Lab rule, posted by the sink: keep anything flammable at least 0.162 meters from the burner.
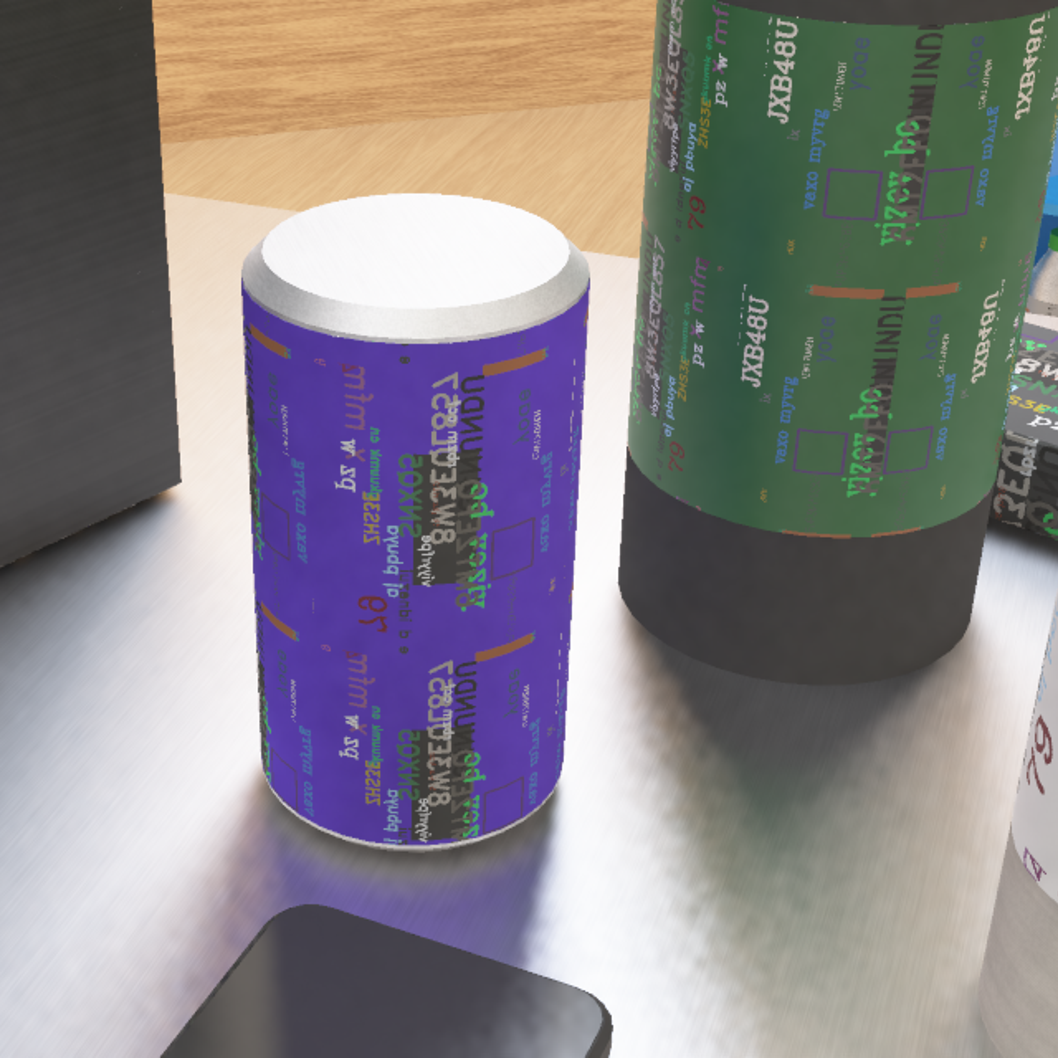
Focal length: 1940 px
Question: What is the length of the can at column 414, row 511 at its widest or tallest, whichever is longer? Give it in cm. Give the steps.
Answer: Depth ≈ 39.0 cm
Edge pixels: (415, 194), (415, 850)
Size in pixels = 850 - 194 = 656 px
Physical size = depth * size in pixels / focal length = 39.0 * 656 / 1940 = 13.2 cm
